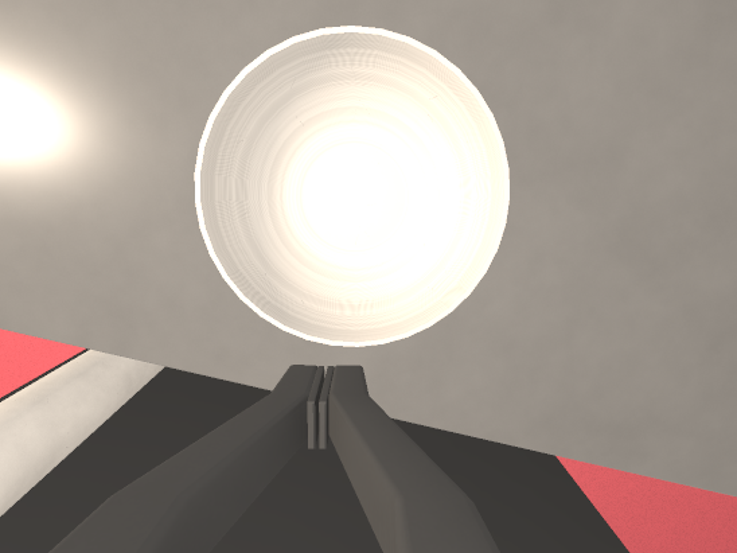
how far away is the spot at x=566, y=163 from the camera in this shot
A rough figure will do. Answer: 25 centimetres
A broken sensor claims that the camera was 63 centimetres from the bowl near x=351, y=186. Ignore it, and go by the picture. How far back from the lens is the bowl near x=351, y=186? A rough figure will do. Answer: 25 centimetres
